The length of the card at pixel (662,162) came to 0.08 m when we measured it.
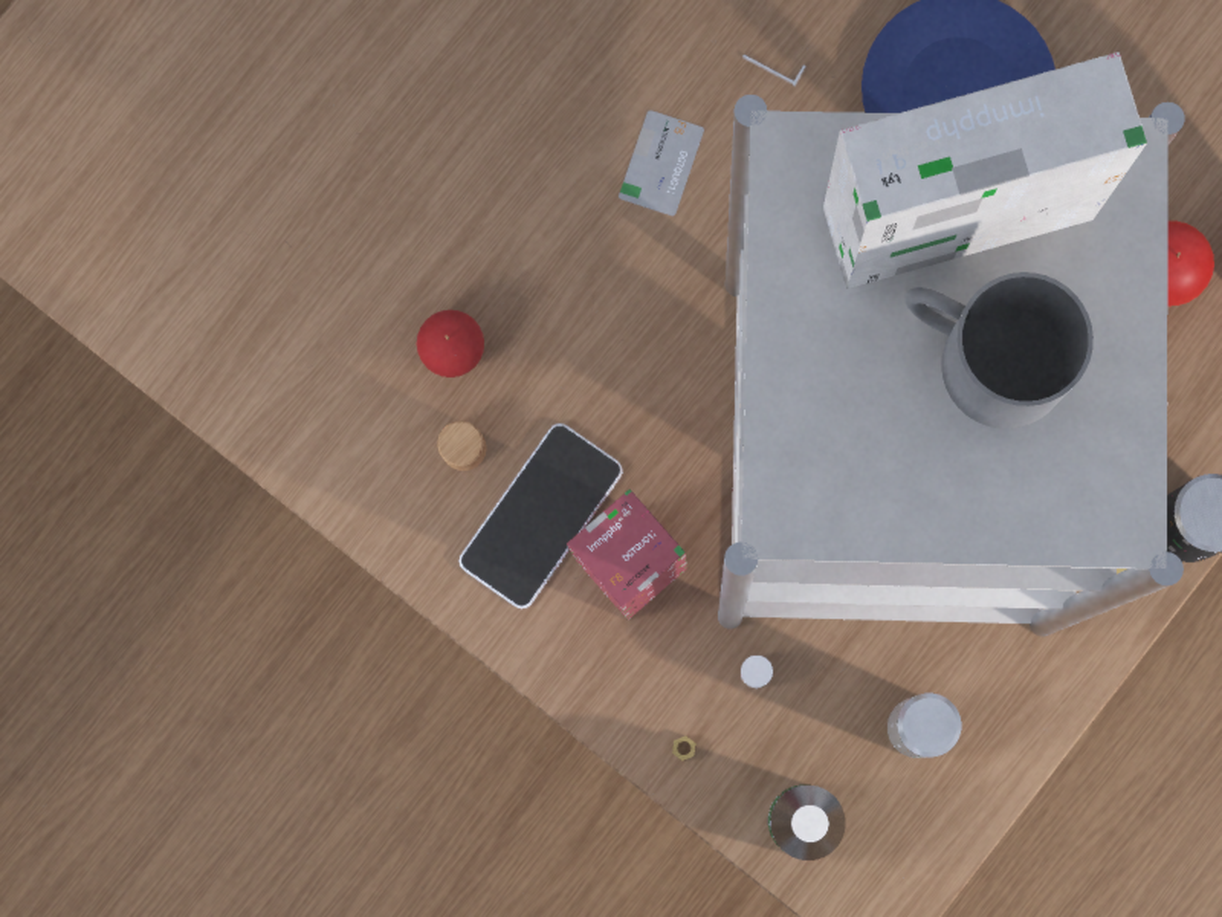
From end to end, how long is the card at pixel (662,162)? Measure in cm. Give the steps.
True size = 8.0 cm (from the question)
So the length is 8.0 cm.
